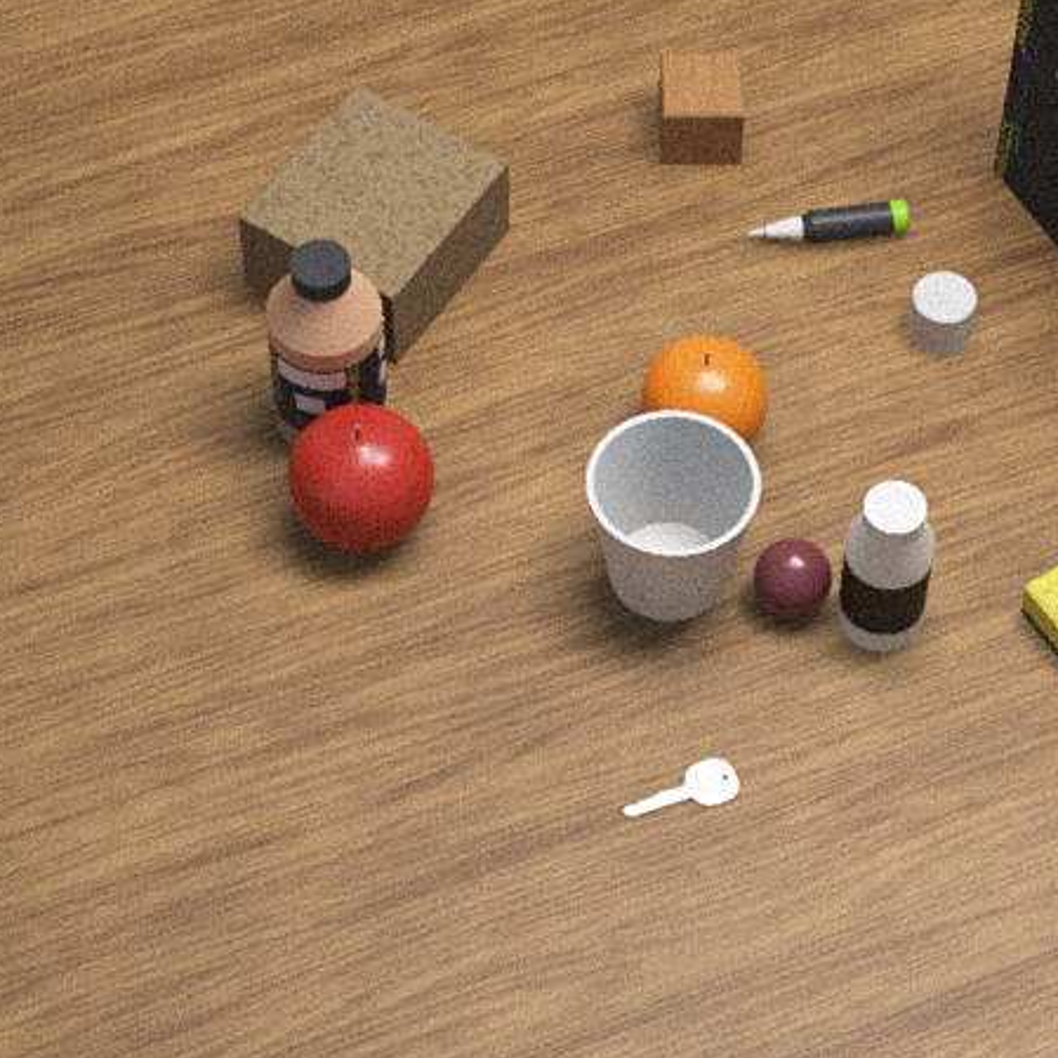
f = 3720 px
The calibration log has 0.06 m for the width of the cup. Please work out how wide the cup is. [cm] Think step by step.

Real size ≈ 6.0 cm, as given
There's nothing to calculate: the width is 6.0 cm.
